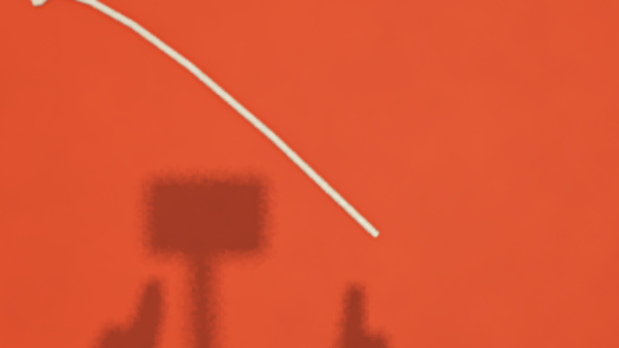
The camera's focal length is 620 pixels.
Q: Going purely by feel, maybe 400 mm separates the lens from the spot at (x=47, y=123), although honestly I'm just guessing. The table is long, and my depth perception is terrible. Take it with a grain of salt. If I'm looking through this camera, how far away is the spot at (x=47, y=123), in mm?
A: 372 mm
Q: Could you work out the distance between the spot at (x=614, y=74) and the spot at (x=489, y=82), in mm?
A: 70 mm
